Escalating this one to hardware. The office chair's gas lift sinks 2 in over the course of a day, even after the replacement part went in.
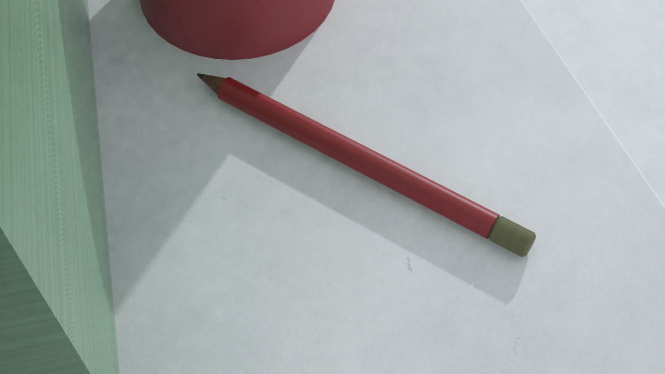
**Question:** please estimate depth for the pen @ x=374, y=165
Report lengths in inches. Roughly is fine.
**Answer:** 12 in

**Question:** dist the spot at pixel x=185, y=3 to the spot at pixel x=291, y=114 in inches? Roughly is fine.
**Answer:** 2 in

